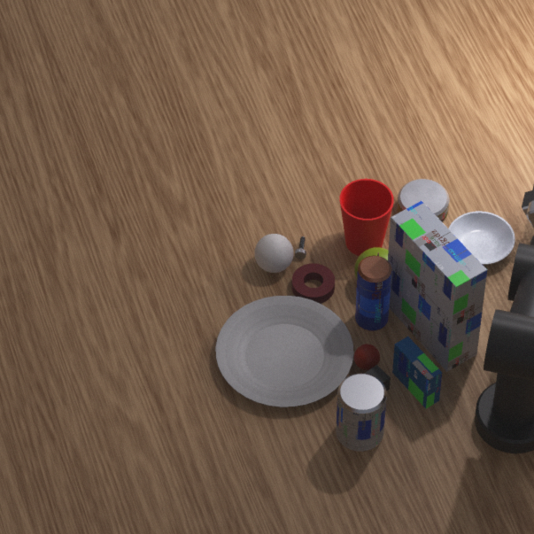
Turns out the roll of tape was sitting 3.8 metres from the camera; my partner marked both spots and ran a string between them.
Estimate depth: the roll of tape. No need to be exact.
3.8 metres

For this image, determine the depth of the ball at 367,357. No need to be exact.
3.7 metres

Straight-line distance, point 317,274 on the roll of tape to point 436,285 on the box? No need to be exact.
0.3 metres

